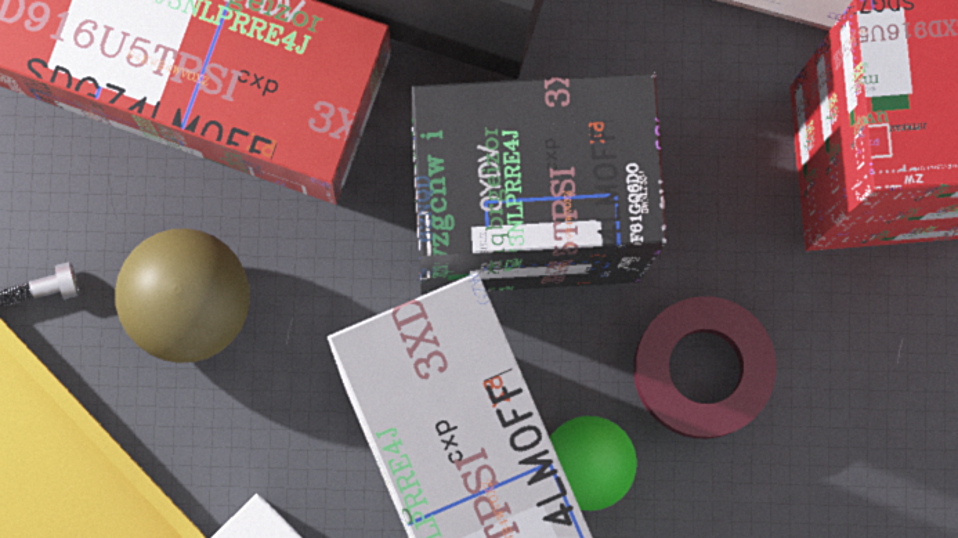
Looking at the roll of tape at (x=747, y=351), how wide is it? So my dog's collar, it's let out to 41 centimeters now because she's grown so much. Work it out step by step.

Depth ≈ 138.3 cm
Edges: (640, 399), (768, 335)
Span in pixels = sqrt((768 - 640)^2 + (399 - 335)^2) = 143 px
Focal length ≈ 3260 px
True span = depth * span in pixels / focal length = 138.3 * 143 / 3260 = 6.1 cm
